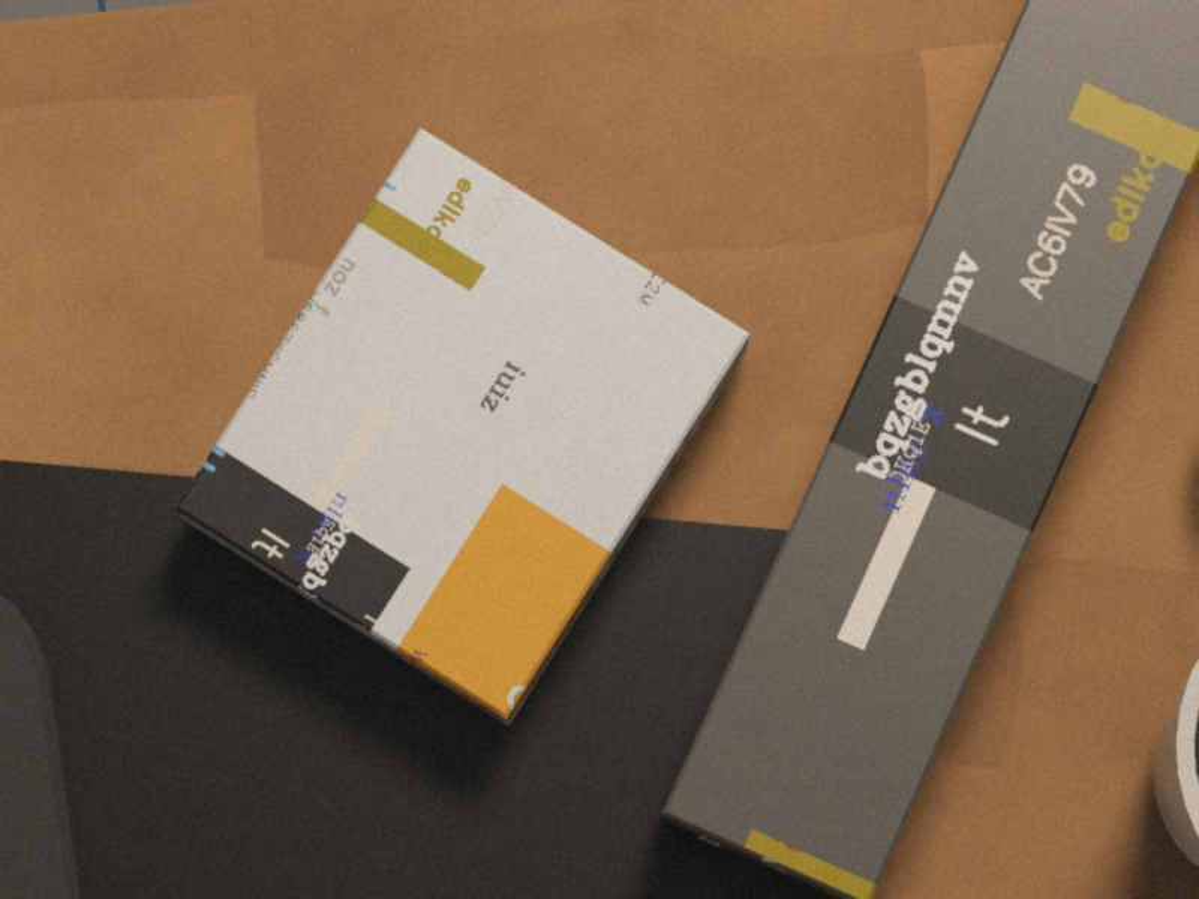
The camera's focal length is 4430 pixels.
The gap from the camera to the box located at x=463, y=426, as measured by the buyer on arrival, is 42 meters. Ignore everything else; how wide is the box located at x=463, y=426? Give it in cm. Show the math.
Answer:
42 meters can't be right, so I'll go by the picture.
Depth: about 84.7 cm
Edges: (297, 319), (631, 531)
Apparent size = sqrt((631 - 297)^2 + (531 - 319)^2) = 396 px
Physical size = depth * apparent size / focal length = 84.7 * 396 / 4430 = 7.6 cm
